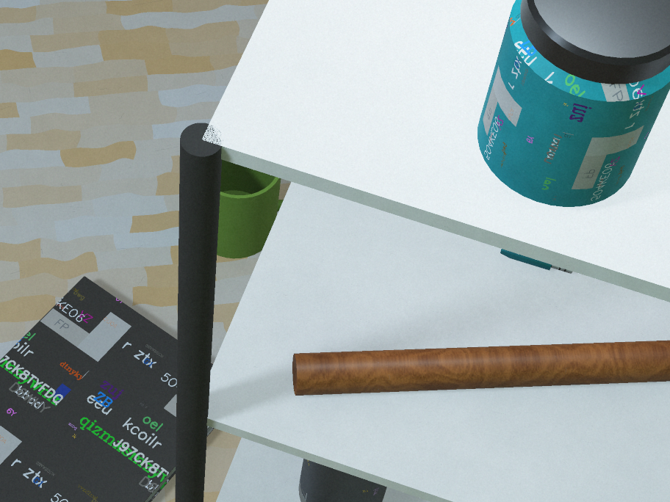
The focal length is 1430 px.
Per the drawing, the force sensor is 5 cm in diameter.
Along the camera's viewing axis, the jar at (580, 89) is 55 cm out.
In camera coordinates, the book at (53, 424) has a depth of 110 cm.
